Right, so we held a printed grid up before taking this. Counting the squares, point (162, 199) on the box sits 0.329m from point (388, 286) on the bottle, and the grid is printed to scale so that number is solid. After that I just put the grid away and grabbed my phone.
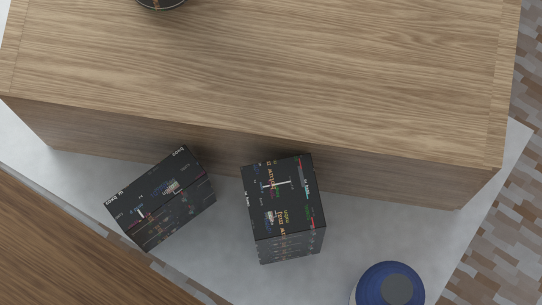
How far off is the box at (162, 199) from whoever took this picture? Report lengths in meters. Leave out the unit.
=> 1.471
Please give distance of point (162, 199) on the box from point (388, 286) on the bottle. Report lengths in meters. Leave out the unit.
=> 0.329
